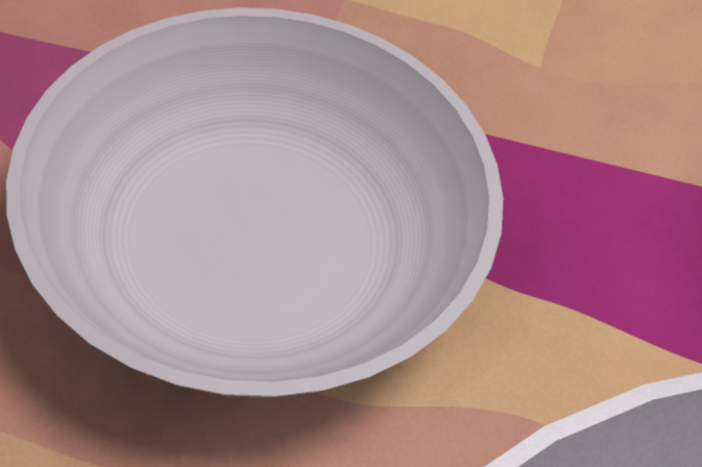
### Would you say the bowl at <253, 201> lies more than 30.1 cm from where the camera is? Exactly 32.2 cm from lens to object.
Yes

